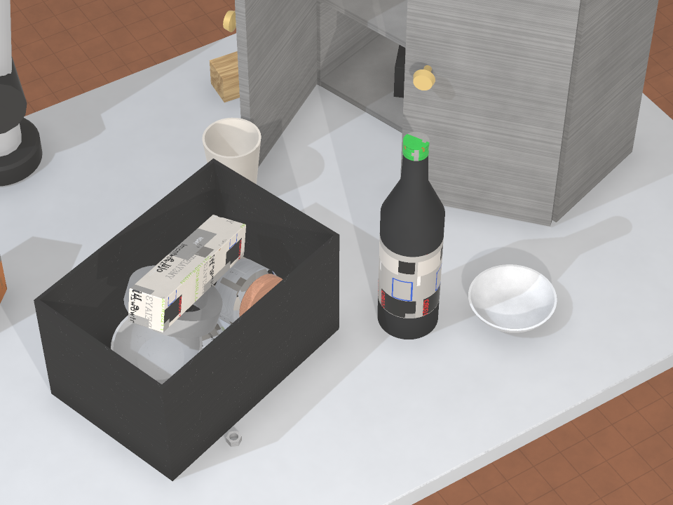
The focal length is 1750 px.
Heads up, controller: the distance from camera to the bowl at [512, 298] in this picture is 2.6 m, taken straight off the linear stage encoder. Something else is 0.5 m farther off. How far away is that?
3.1 m.

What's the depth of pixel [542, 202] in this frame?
Approx. 2.67 m.

